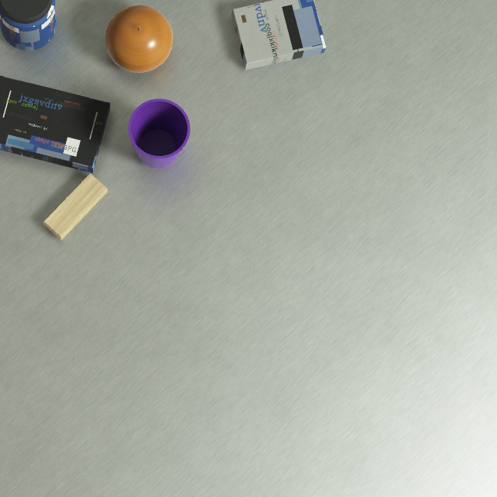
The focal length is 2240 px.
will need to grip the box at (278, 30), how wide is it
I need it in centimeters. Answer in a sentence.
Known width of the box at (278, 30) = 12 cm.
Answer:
In reality, the box at (278, 30) is 12 cm wide.
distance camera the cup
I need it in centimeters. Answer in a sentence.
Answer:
The camera is separated from the cup by 321 cm.
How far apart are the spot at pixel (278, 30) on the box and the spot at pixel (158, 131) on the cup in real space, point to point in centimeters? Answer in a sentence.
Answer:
The spot at pixel (278, 30) on the box and the spot at pixel (158, 131) on the cup are 22 cm apart.
